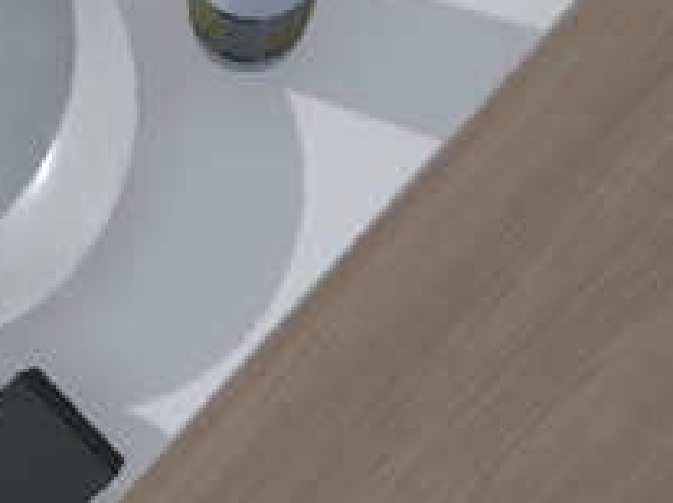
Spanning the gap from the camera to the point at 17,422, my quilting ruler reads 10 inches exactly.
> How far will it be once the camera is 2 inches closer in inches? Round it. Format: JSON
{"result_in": 8}
